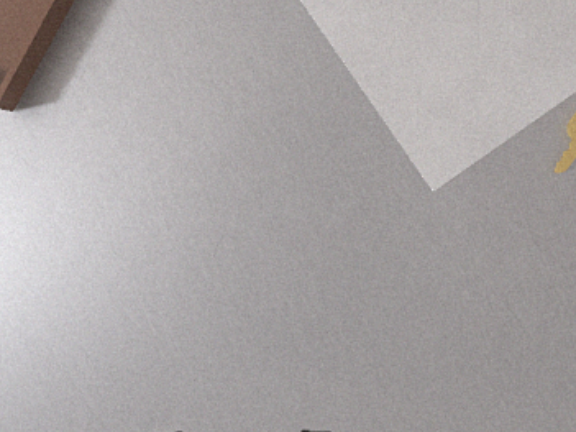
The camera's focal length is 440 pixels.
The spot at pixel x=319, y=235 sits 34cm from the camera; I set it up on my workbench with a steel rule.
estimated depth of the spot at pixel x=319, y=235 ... 34cm.
